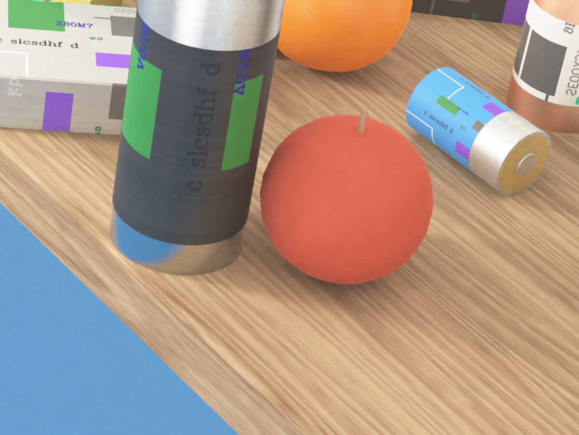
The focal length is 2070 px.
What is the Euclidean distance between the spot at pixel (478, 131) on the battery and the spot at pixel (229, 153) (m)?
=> About 0.151m.
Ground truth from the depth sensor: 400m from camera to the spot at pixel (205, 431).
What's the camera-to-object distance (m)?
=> Roughly 1.96m. The 400m figure must have the wrong number or unit.
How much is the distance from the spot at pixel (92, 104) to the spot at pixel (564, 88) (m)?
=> About 0.223m.
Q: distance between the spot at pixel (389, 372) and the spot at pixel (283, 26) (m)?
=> About 0.219m.
